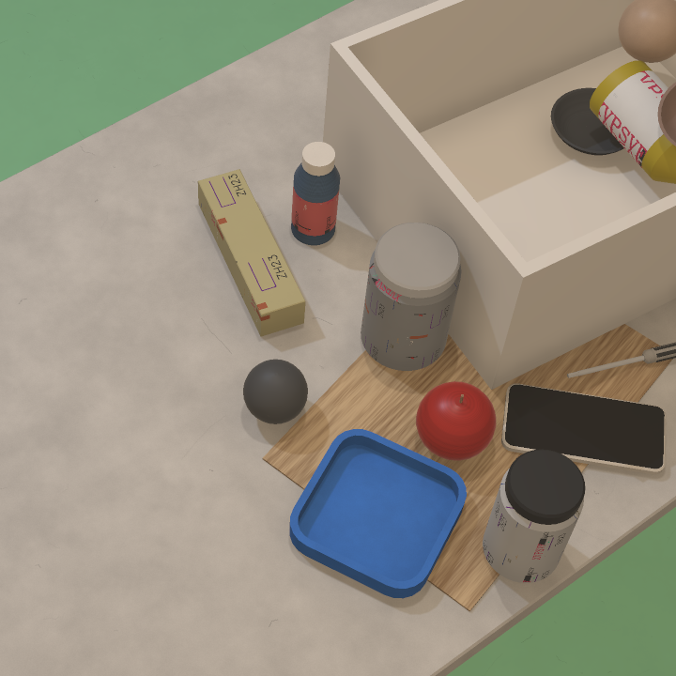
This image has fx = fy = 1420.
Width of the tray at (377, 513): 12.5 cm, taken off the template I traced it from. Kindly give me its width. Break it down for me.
True size = 12.5 cm (from the question)
No estimate is needed, so the answer is 12.5 cm.
